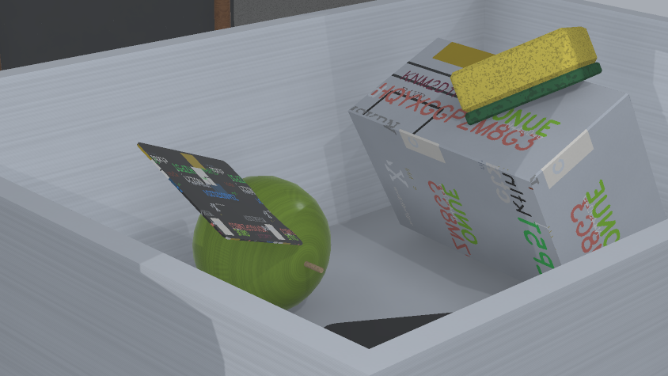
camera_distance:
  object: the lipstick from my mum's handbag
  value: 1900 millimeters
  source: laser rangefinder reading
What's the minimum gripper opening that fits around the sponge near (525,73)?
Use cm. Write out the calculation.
Depth ≈ 60.6 cm
Opposite edges: (515, 46), (536, 99)
Size in the image = √((536 - 515)² + (99 - 46)²) = 57 px
Focal length ≈ 1330 px
Real size = depth · size in the image / focal length = 60.6 · 57 / 1330 = 2.6 cm
